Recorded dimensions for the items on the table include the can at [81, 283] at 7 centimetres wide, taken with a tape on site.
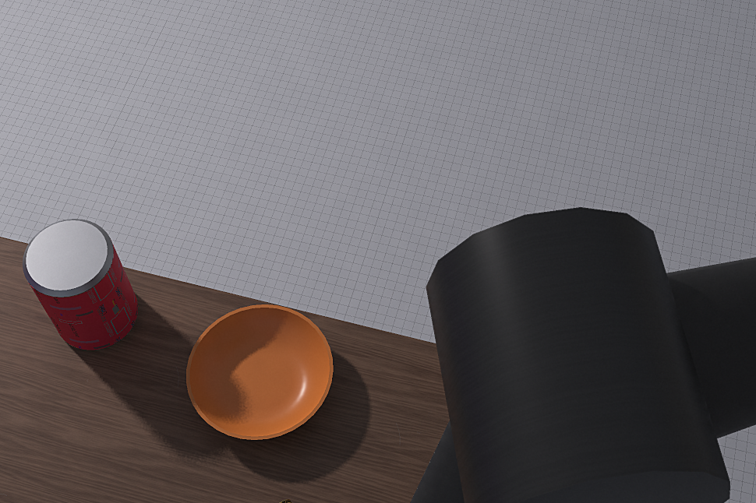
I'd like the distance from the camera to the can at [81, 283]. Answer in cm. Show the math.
True size ≈ 7.0 cm (given)
Endpoints: (44, 307), (120, 261)
Size in pixels = sqrt((120 - 44)^2 + (307 - 261)^2) = 89 px
Focal length ≈ 1150 px
Distance = focal length * true size / size in pixels = 1150 * 7.0 / 89 = 90.4 cm
